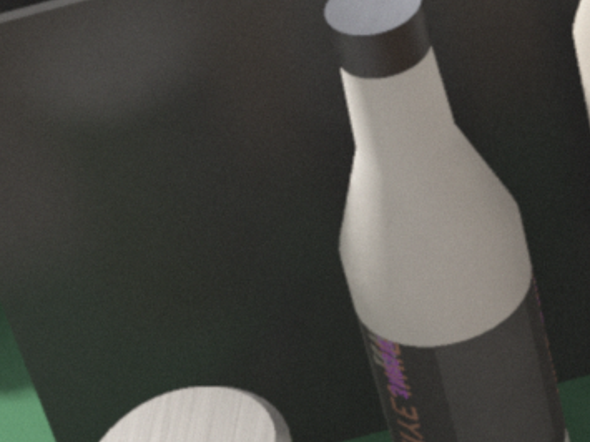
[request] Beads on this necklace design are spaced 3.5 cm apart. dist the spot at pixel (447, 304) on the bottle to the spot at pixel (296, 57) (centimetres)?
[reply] 10.3 cm
